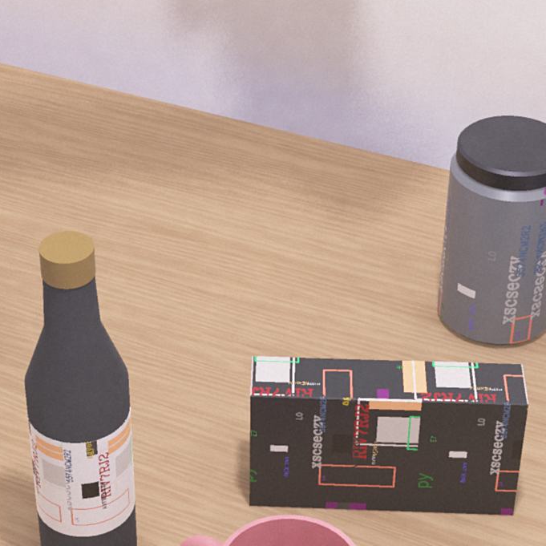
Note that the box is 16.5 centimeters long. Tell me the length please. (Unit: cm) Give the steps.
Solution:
Actual size: about 16.5 cm (given)
Answer: 16.5 cm
